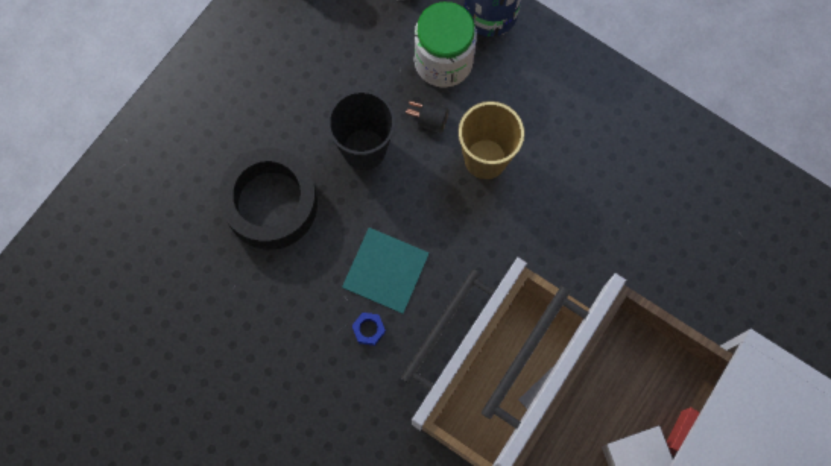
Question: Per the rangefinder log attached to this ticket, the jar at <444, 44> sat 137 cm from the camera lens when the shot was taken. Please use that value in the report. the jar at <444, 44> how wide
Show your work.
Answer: Depth ≈ 137.0 cm, as given
Opposite edges: (415, 44), (474, 44)
Apparent size = 474 - 415 = 59 px
Focal length ≈ 1210 px
Actual size = depth * apparent size / focal length = 137.0 * 59 / 1210 = 6.7 cm
